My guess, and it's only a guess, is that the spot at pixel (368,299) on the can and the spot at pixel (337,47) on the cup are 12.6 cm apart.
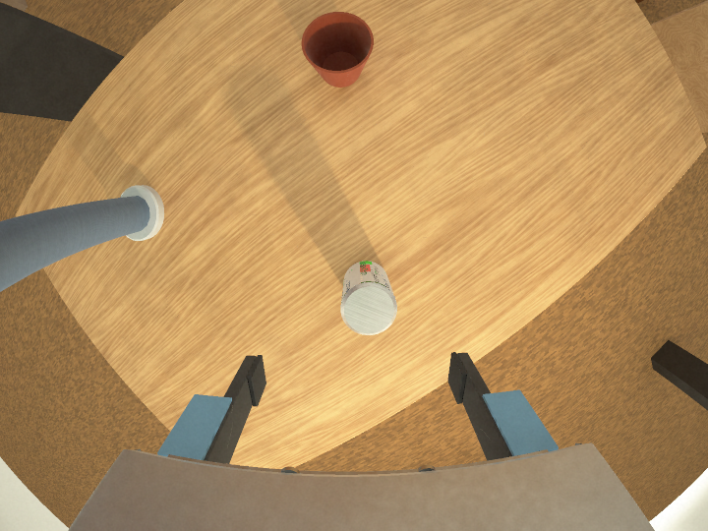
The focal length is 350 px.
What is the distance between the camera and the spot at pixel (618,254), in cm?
About 137.4 cm from the camera.
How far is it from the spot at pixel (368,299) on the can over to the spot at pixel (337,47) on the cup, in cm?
Around 34.8 cm, point to point.
